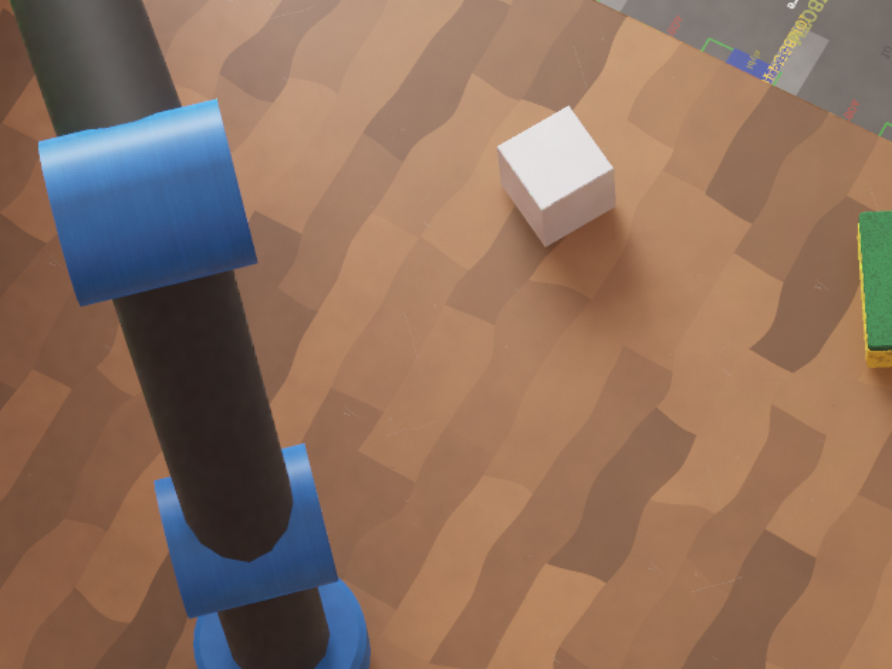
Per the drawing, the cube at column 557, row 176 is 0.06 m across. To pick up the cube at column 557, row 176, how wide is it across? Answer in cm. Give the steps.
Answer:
Actual size ≈ 6.0 cm (your figure)
Answer: 6.0 cm
